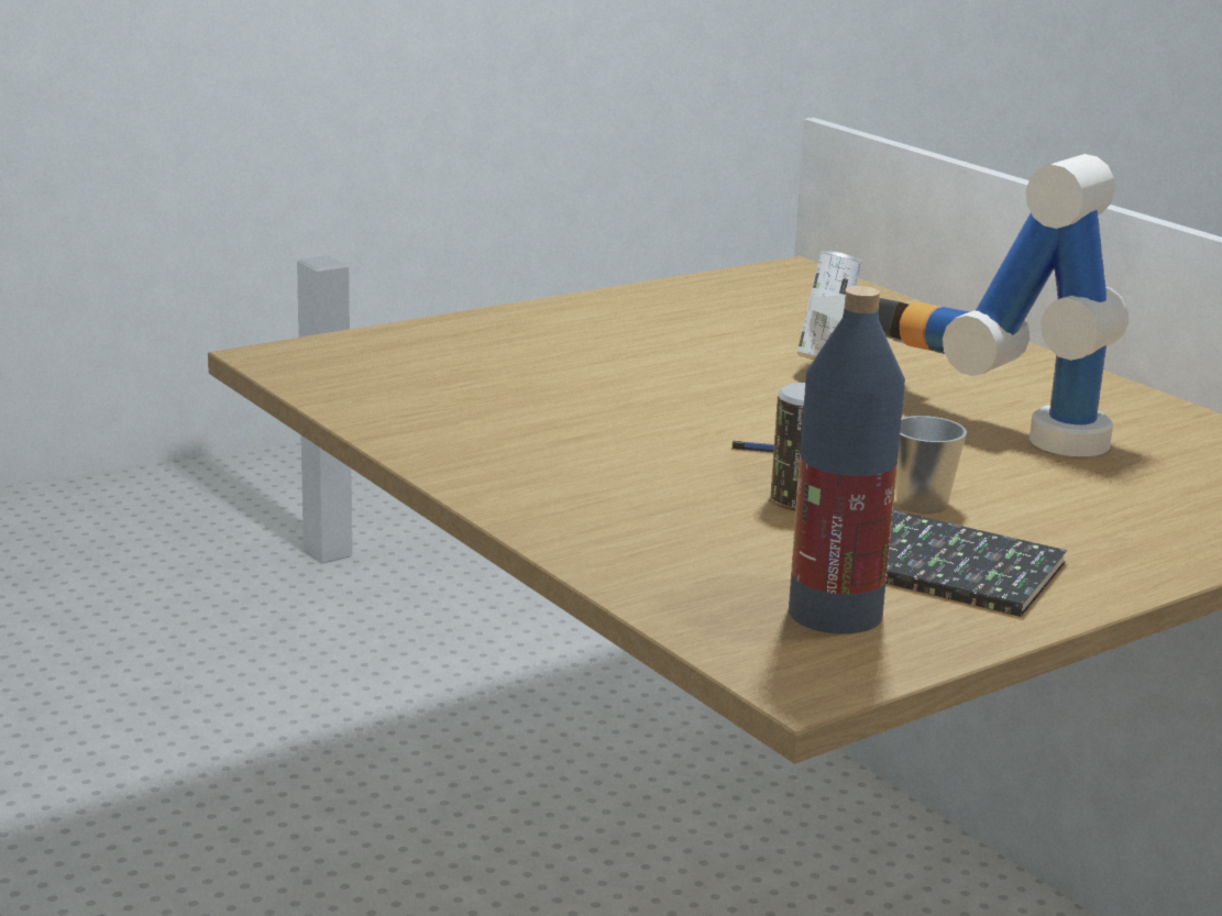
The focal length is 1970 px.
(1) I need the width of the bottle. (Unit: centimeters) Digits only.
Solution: 9
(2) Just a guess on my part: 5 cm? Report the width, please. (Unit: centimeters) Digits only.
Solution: 9
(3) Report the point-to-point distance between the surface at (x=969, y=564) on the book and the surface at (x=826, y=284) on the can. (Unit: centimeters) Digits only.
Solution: 60
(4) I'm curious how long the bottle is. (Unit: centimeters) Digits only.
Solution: 32
